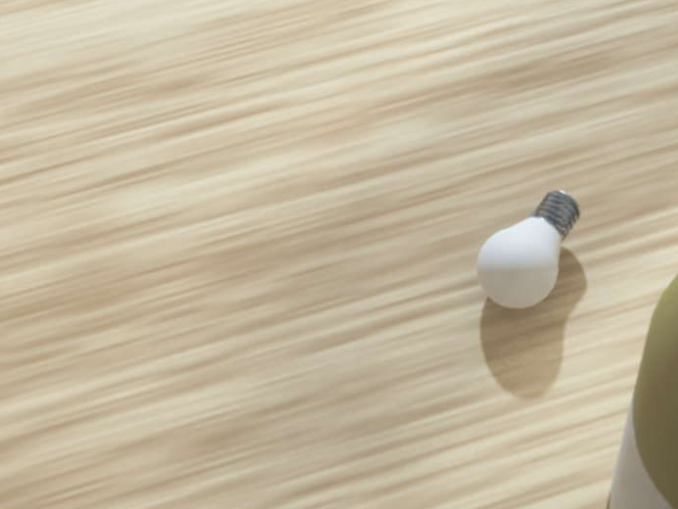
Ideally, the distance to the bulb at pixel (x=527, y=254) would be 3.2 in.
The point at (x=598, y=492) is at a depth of 17.8 in.
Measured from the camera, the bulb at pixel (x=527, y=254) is 18.3 in away.
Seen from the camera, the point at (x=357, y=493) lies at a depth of 17.9 in.
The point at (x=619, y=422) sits 18.2 in from the camera.
